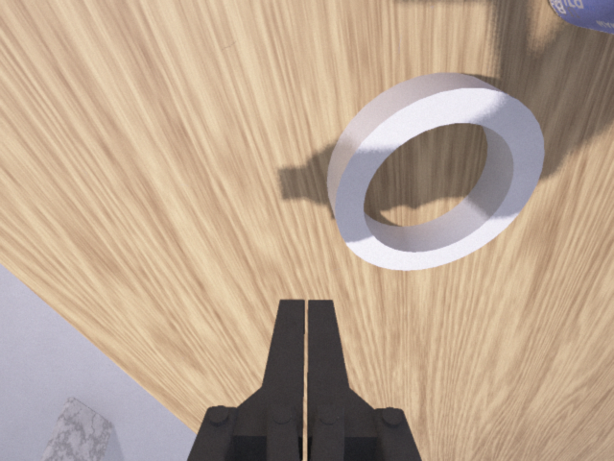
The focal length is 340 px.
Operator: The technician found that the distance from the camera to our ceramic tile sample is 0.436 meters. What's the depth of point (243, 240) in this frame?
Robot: approximately 0.204 meters
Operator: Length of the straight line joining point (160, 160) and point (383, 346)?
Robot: approximately 0.235 meters
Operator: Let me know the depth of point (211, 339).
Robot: approximately 0.262 meters
